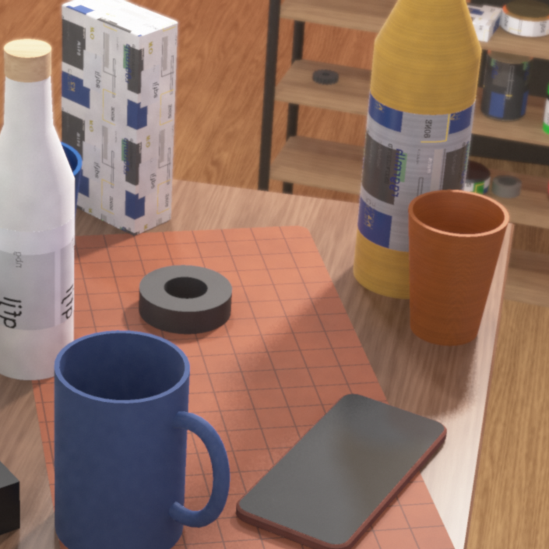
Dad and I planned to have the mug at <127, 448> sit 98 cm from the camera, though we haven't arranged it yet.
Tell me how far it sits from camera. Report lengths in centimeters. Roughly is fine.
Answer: 107
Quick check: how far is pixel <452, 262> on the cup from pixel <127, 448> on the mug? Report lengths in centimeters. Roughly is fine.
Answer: 33
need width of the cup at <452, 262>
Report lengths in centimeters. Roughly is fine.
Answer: 6
